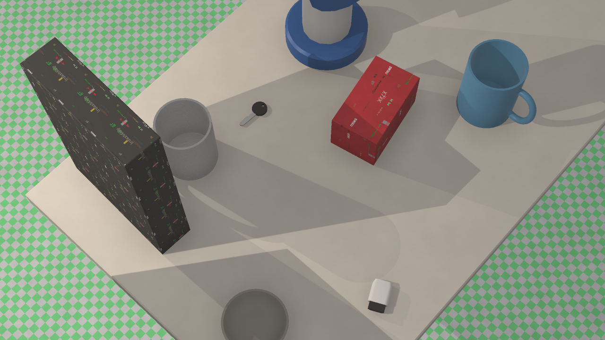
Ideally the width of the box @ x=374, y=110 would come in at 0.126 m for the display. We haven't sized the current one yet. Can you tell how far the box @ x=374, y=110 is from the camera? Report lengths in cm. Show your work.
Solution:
Real size ≈ 8.5 cm
Edges: (349, 93), (399, 125)
Apparent size = sqrt((399 - 349)^2 + (125 - 93)^2) = 59 px
Focal length ≈ 890 px
Distance from the camera = focal length * real size / apparent size = 890 * 8.5 / 59 = 128.2 cm
